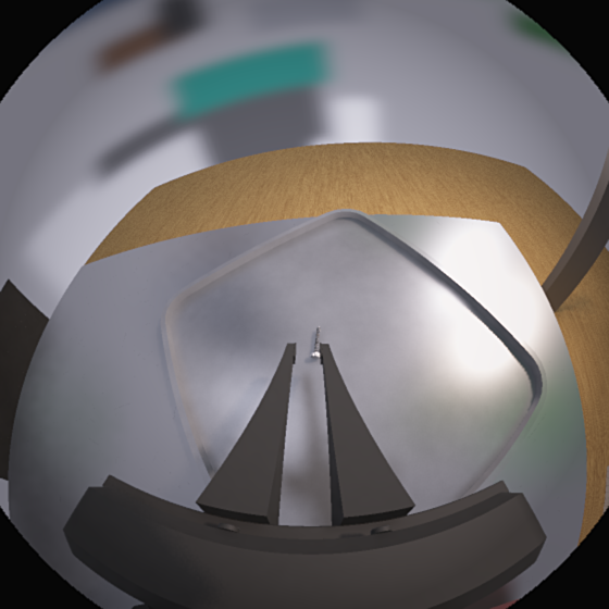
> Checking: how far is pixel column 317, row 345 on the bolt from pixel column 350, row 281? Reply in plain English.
Taking depth into account, pixel column 317, row 345 on the bolt and pixel column 350, row 281 are 75 millimetres apart.
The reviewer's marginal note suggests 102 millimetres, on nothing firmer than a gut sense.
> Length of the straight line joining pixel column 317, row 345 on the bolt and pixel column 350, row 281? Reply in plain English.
Between pixel column 317, row 345 on the bolt and pixel column 350, row 281, the distance is 75 millimetres.
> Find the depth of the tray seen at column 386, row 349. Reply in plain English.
The distance between the lens and the tray seen at column 386, row 349 is 167 millimetres.
